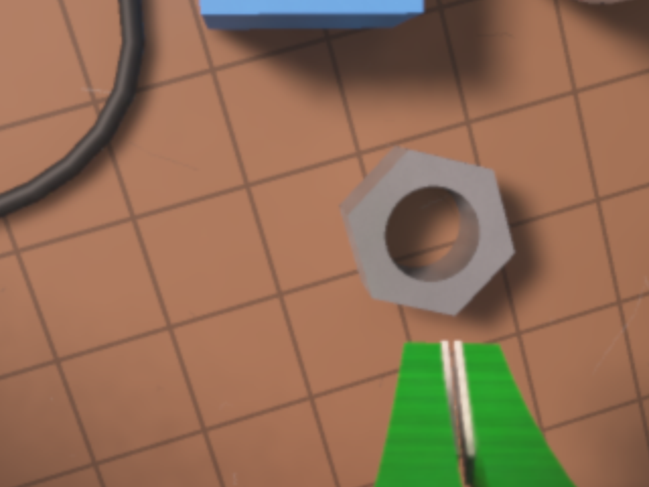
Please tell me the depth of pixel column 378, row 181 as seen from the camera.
Approx. 17.6 cm
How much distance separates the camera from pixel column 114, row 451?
Approx. 19.7 cm
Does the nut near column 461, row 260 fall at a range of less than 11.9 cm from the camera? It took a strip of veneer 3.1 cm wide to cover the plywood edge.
No
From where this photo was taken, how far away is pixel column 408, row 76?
Approx. 19 cm
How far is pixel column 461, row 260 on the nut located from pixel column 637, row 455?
Approx. 7.4 cm
